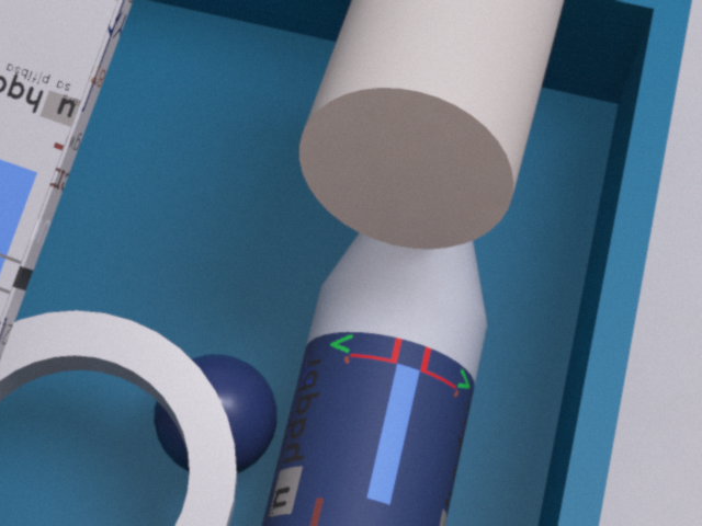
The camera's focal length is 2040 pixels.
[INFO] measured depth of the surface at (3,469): 28.2 inches
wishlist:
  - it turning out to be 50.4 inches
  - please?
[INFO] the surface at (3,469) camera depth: 28.2 inches
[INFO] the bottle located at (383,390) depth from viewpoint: 26.5 inches
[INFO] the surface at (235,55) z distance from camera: 31.1 inches
